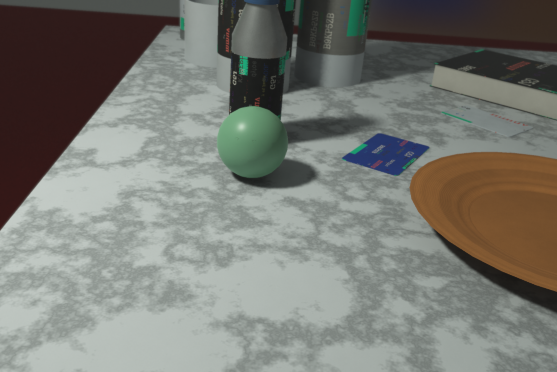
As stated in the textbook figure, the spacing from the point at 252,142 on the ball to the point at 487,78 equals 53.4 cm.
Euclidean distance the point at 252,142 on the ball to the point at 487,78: 53.4 cm
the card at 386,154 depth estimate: 69.6 cm
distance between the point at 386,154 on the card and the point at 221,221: 26.4 cm
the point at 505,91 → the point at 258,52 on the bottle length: 47.8 cm
